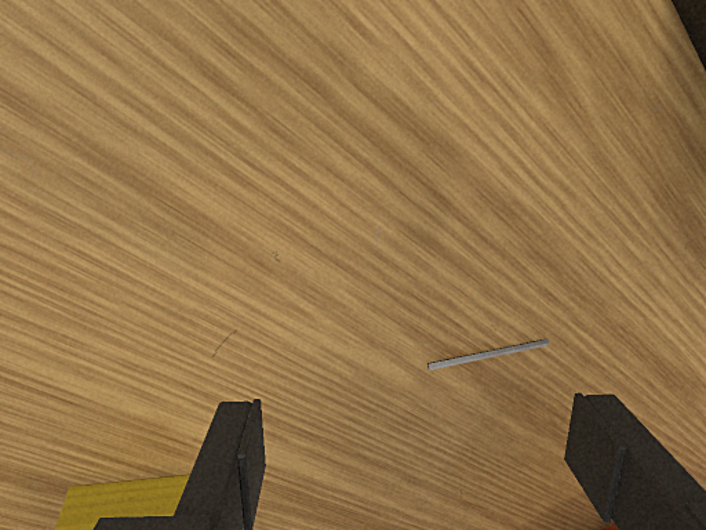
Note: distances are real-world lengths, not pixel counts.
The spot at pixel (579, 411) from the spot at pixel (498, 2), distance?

11 centimeters.

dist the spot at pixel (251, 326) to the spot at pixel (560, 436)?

17.5 centimeters.

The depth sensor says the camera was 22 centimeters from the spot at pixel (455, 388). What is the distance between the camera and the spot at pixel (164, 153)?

14.2 centimeters.

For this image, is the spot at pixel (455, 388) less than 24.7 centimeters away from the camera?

Yes.

